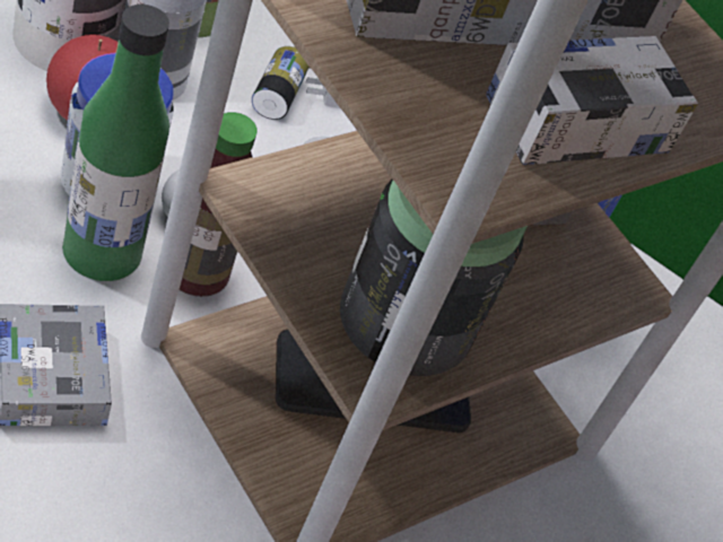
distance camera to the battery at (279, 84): 1217 mm
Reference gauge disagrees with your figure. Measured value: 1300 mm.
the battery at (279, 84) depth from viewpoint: 1300 mm
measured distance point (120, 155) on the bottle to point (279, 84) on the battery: 284 mm
